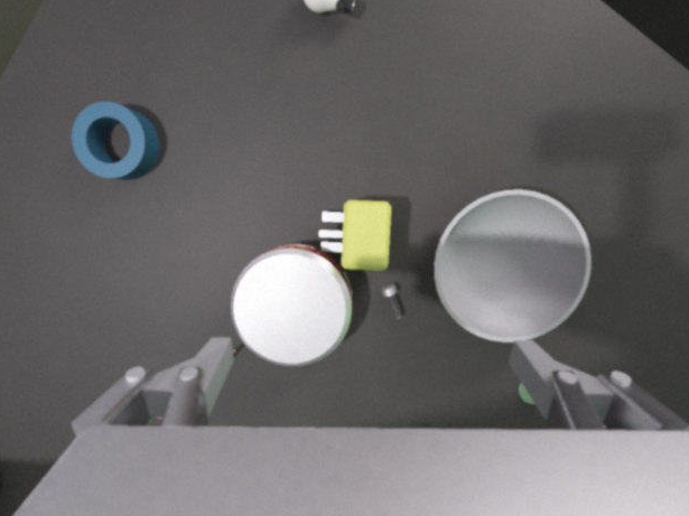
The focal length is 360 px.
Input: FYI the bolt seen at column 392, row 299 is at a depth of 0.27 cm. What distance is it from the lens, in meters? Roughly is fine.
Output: 0.27 cm can't be right. It looks like about 0.27 m.
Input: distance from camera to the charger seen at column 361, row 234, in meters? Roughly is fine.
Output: Roughly 0.23 m.
